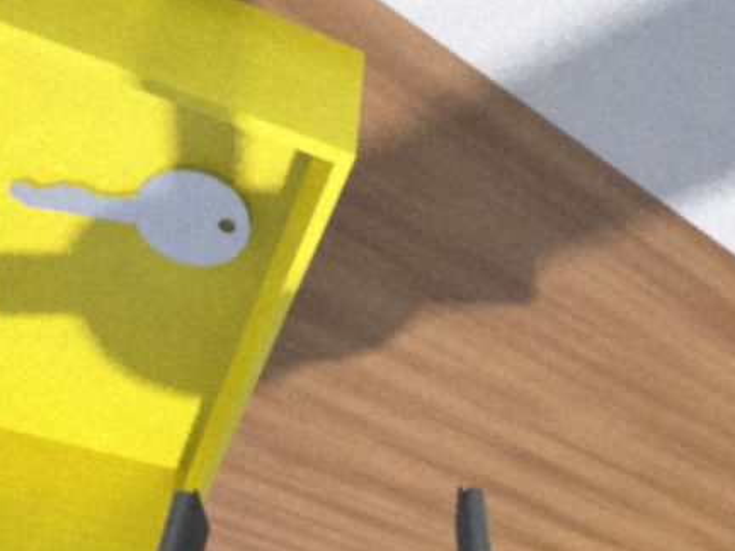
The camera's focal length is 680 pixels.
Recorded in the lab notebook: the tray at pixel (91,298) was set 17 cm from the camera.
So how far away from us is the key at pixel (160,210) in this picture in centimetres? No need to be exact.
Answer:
15
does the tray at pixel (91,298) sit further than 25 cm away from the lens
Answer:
No.
